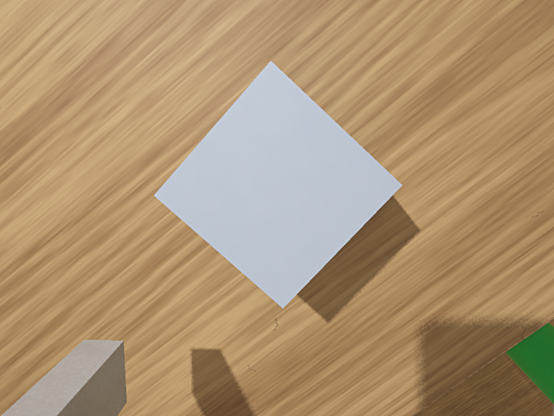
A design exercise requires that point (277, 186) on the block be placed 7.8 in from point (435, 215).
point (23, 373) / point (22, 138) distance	3.5 in
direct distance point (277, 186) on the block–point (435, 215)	2.8 in
